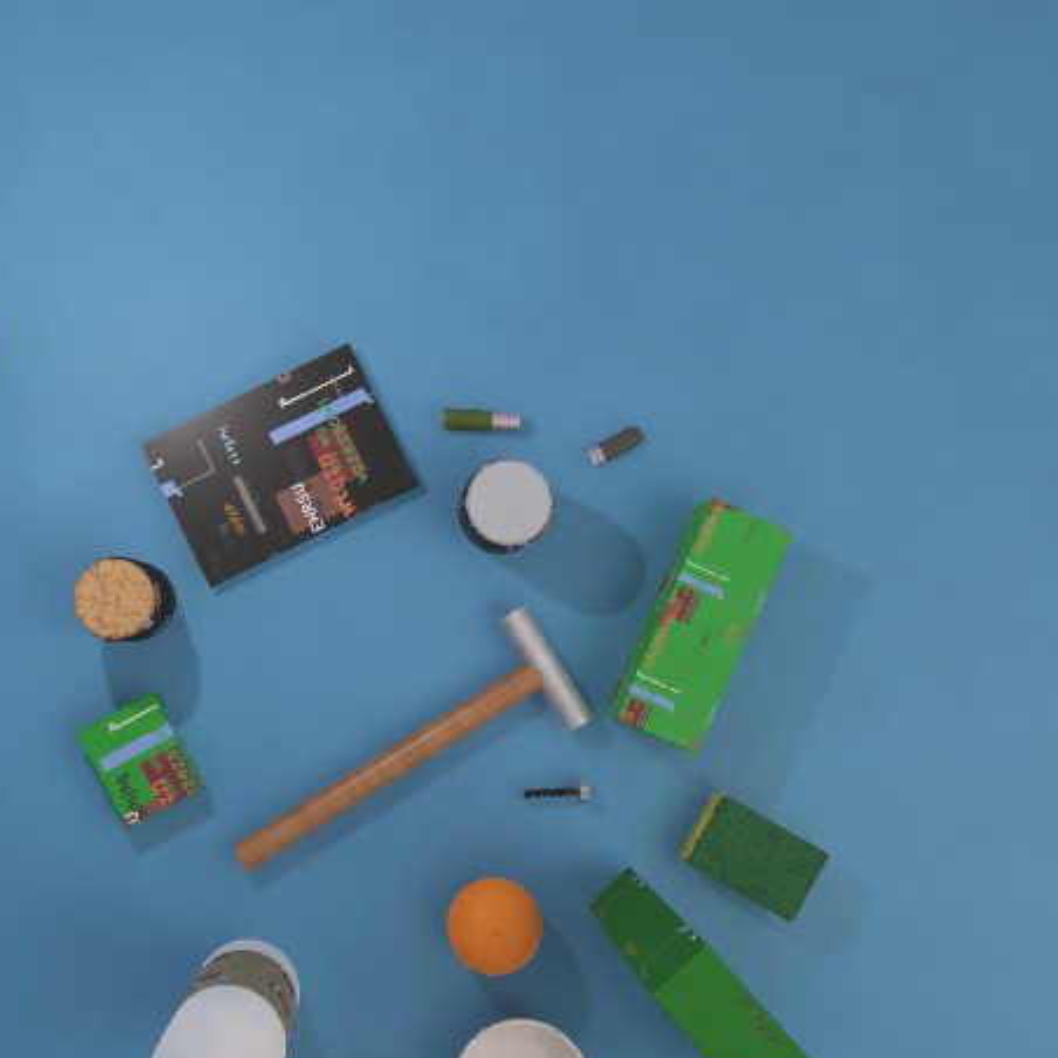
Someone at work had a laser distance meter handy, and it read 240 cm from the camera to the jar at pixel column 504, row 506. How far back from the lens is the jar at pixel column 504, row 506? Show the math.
Depth: about 240.0 cm, as given
There's nothing to calculate: the depth is 240.0 cm.
